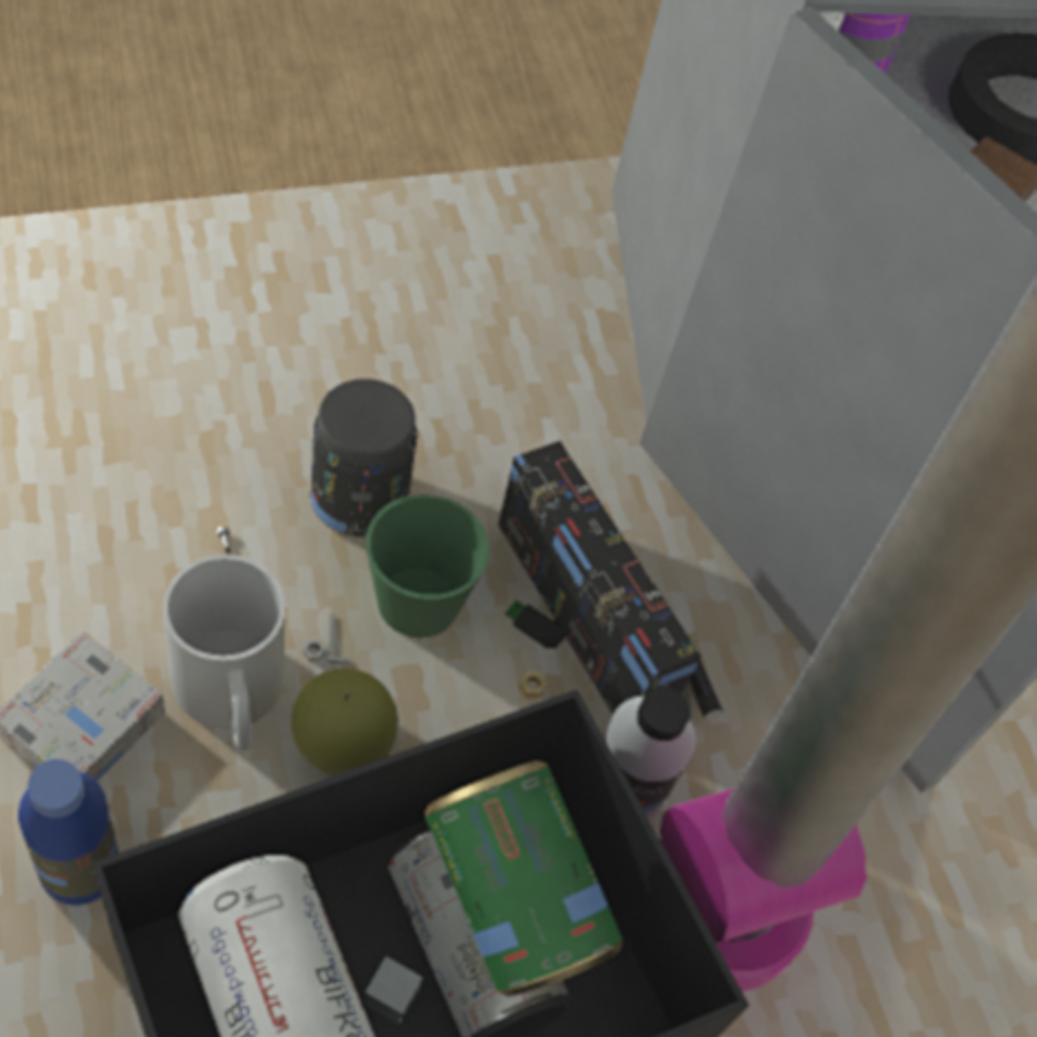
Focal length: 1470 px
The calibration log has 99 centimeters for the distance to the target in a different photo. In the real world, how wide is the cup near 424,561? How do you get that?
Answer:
Depth ~ 100.8 cm
Edges: (369, 565), (486, 565)
Size in the image = 486 - 369 = 117 px
Actual size = depth * size in the image / focal length = 100.8 * 117 / 1470 = 8.0 cm
